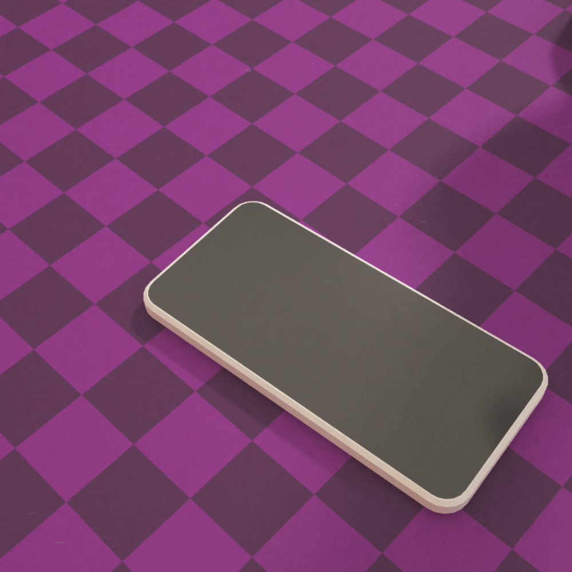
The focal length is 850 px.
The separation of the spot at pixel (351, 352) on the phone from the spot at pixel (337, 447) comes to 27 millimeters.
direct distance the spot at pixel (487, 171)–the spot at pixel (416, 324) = 75 millimeters
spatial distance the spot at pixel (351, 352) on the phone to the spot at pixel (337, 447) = 27 millimeters
